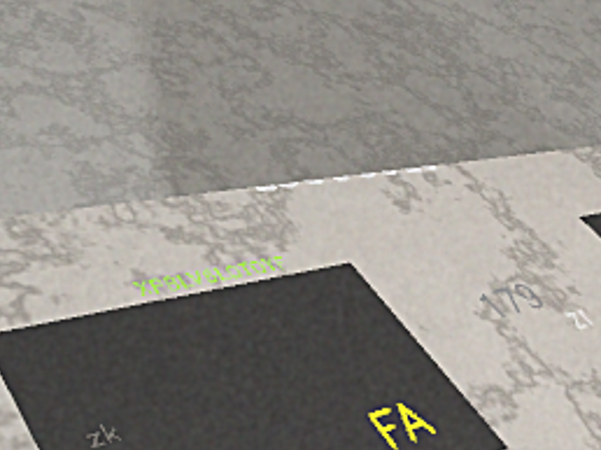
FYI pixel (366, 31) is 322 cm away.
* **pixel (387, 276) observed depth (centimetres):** 47
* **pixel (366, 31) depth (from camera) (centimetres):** 322
